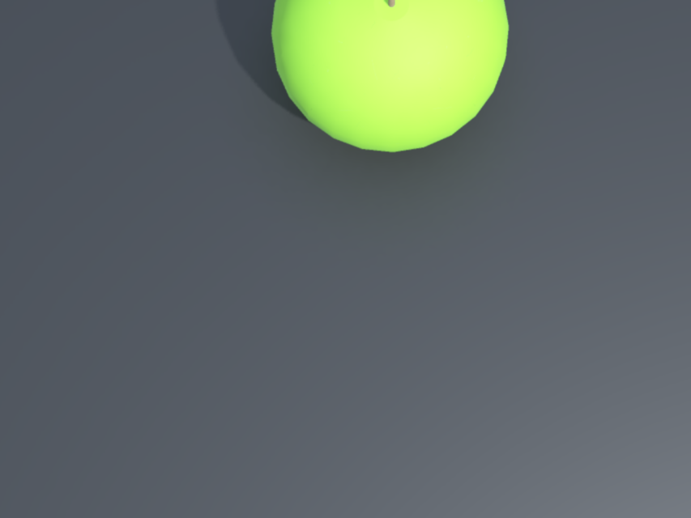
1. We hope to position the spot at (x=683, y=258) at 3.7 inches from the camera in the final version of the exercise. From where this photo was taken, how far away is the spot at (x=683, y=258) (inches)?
33.1 inches.
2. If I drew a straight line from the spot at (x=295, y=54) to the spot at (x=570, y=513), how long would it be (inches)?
7.4 inches.
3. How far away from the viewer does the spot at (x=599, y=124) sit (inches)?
33.5 inches.
